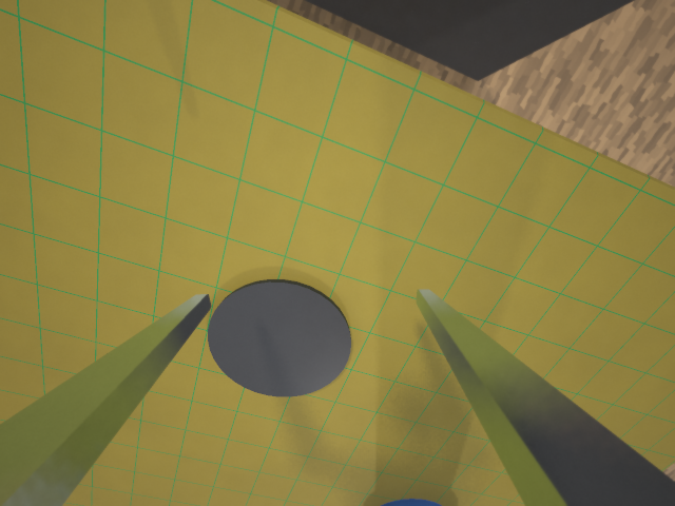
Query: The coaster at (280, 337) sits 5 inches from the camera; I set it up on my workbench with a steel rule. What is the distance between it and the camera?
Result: 5 inches.
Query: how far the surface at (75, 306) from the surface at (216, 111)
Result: Roughly 5 inches.
